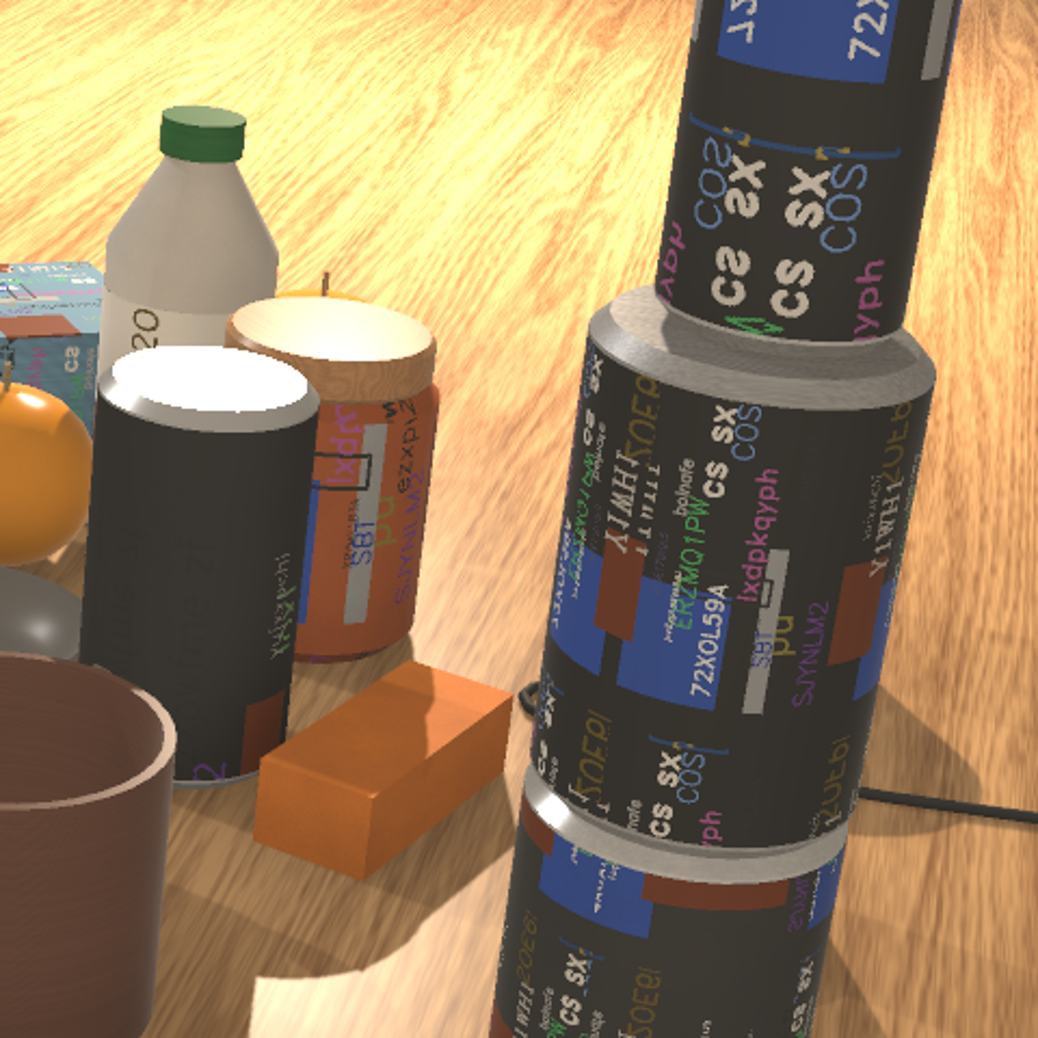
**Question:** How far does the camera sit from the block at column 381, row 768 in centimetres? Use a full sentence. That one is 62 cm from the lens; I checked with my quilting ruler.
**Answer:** The z-distance from the camera to the block at column 381, row 768 is 62 cm.

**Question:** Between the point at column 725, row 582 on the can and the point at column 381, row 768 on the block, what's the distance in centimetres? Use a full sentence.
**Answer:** The vector from the point at column 725, row 582 on the can to the point at column 381, row 768 on the block has a length of 19.1 cm.

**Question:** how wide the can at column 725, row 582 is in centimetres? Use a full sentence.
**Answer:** In reality, the can at column 725, row 582 is 5.4 cm wide.

